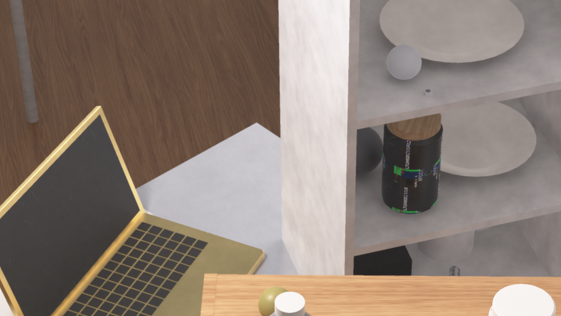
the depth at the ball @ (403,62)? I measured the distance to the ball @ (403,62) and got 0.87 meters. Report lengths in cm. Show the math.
Distance ≈ 87.0 cm (as stated)
No estimate is needed, so the answer is 87.0 cm.
